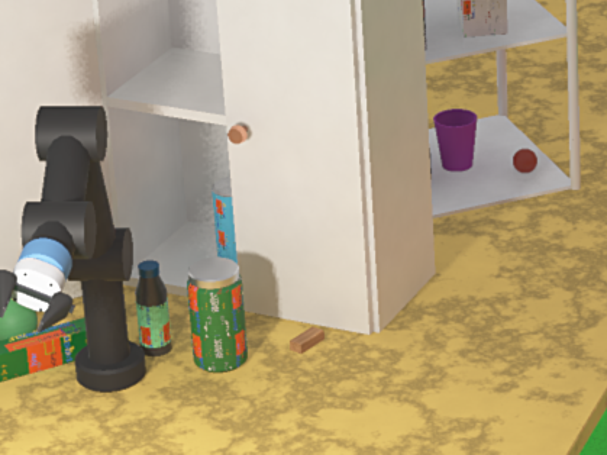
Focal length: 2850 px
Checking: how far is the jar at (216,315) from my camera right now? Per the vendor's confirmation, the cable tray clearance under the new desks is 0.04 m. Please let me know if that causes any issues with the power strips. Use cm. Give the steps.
Actual size ≈ 7.4 cm
Edge pixels: (190, 317), (244, 313)
Size in the image = √((244 − 190)² + (317 − 313)²) = 54 px
Depth = focal length × actual size / size in the image = 2850 × 7.4 / 54 = 390.6 cm
